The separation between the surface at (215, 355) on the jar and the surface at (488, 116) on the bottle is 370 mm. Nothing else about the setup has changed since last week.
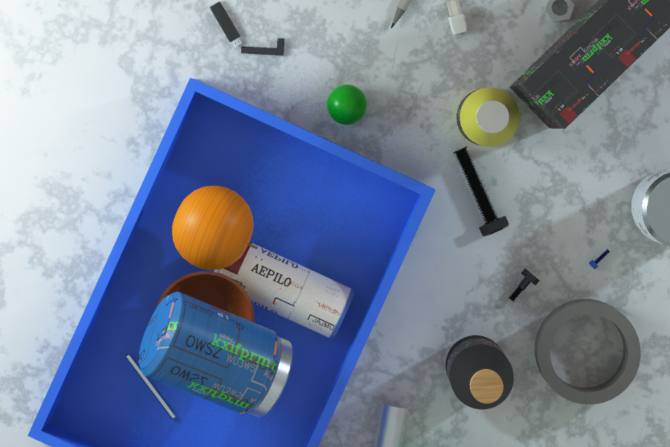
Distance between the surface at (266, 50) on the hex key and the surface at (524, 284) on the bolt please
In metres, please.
It comes to 0.37 m.

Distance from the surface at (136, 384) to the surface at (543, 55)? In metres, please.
0.56 m

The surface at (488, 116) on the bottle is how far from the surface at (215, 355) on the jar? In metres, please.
0.37 m

